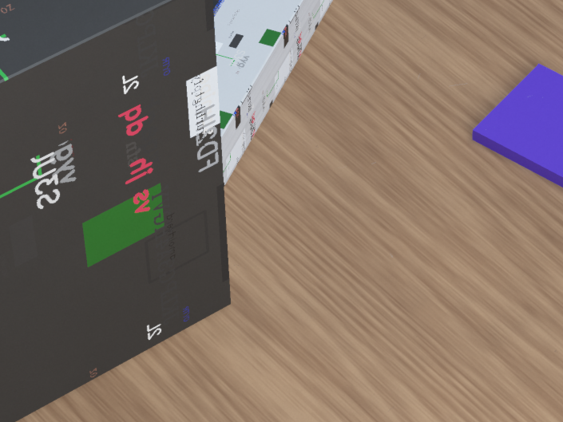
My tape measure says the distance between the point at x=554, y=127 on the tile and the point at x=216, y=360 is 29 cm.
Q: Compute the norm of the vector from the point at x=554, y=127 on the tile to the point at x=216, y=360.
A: 29 cm
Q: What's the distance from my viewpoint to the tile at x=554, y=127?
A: Approx. 166 cm
